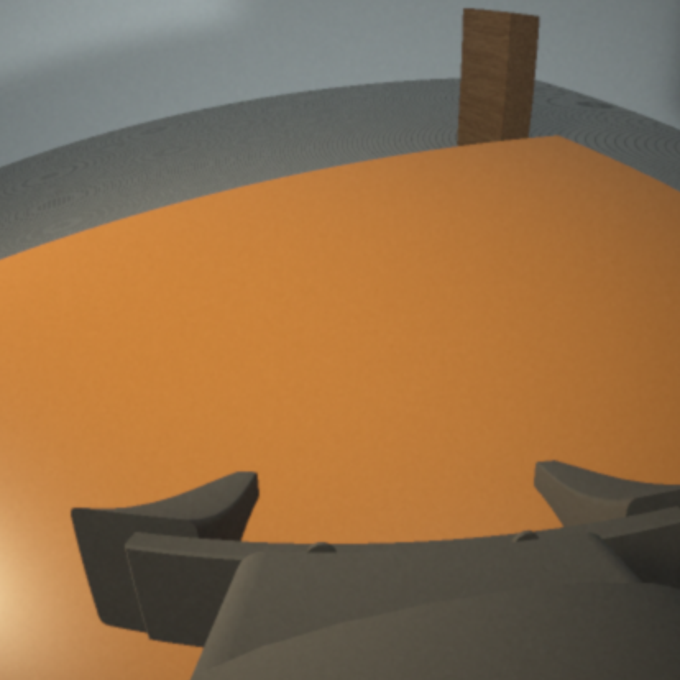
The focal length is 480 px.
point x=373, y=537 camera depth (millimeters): 175
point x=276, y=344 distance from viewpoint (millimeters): 266
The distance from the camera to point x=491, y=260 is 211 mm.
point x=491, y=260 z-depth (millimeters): 211
